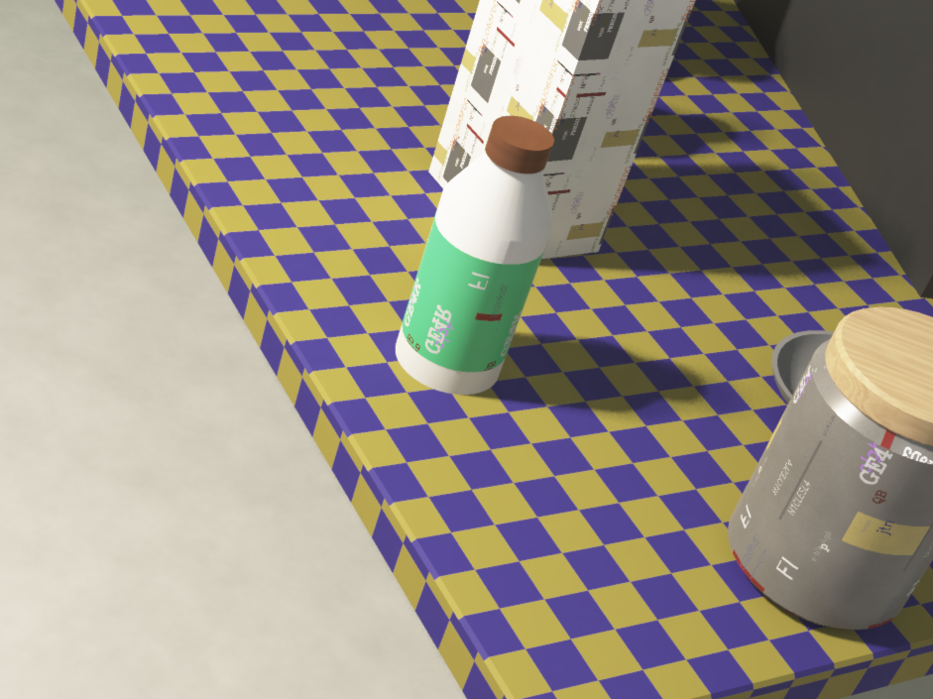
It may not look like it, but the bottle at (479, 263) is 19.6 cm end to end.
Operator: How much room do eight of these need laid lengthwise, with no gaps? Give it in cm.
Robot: 156.8 cm
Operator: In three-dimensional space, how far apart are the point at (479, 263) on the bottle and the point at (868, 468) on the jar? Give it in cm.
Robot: 27.3 cm
